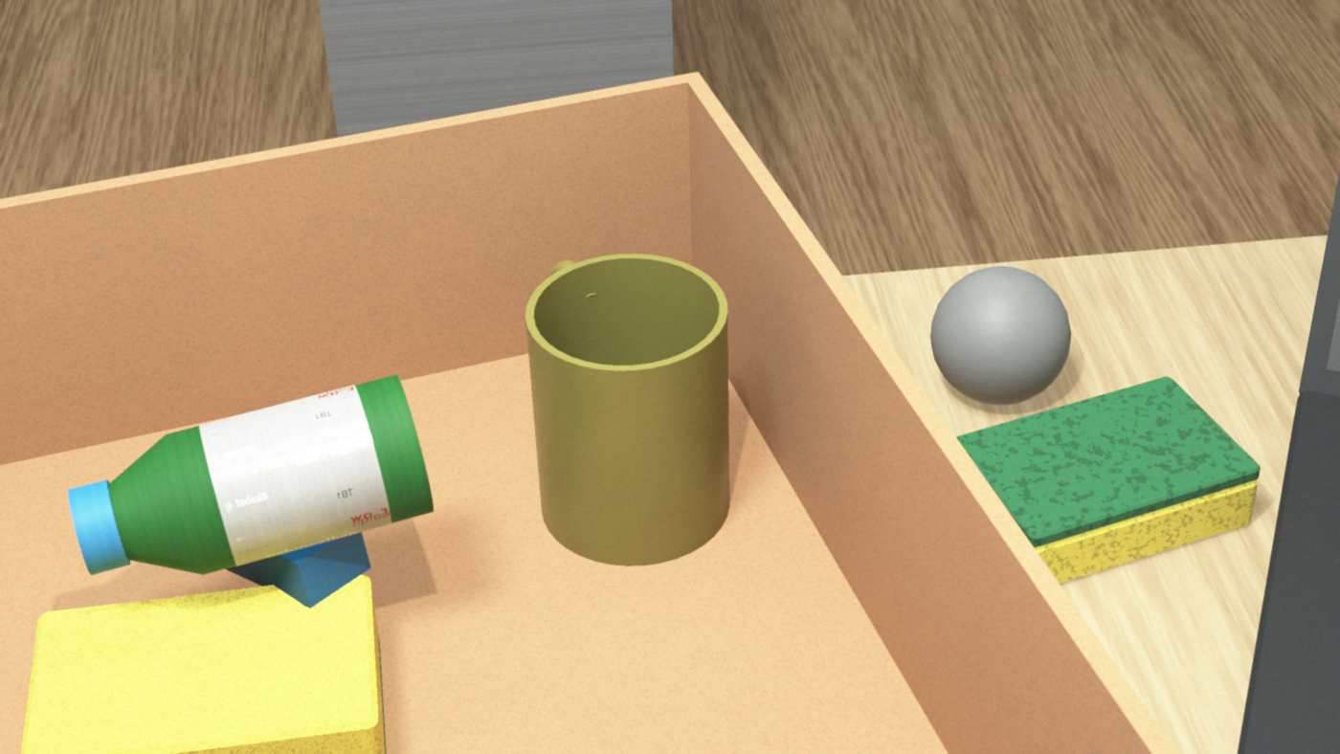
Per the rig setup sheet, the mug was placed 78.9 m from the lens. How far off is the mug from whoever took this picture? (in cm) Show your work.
78.9 m can't be right, so I'll go by the picture.
Actual span ≈ 11.7 cm
Edge pixels: (623, 255), (637, 565)
Span in pixels = √((637 − 623)² + (565 − 255)²) = 310 px
Focal length ≈ 2100 px
Depth = focal length × actual span ÷ span in pixels = 2100 × 11.7 ÷ 310 = 79.3 cm
